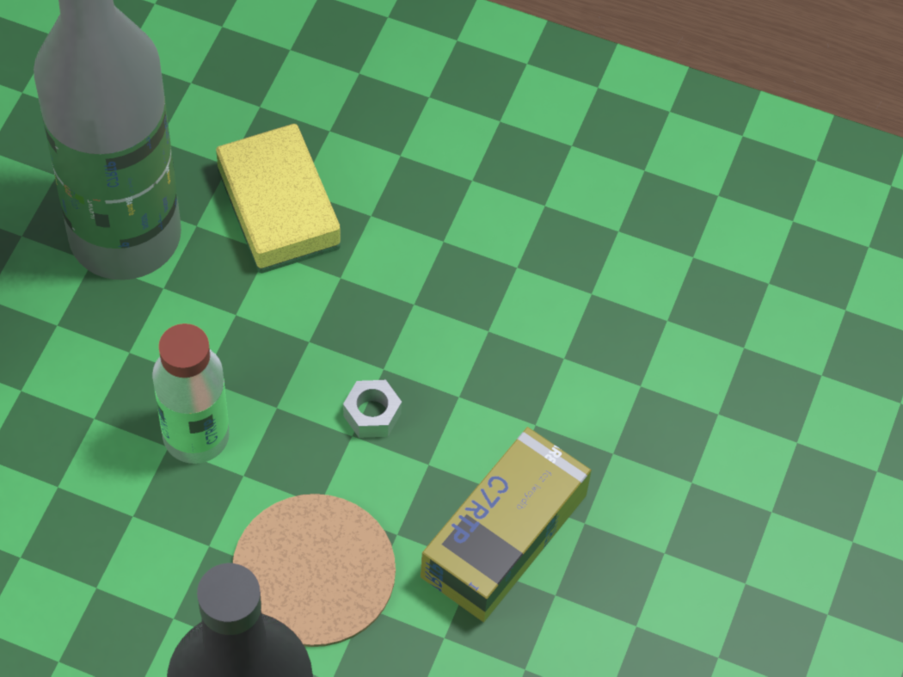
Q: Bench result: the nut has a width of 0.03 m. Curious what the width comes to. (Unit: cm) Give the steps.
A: Real span ≈ 3.0 cm (your figure)
No estimate is needed, so the answer is 3.0 cm.
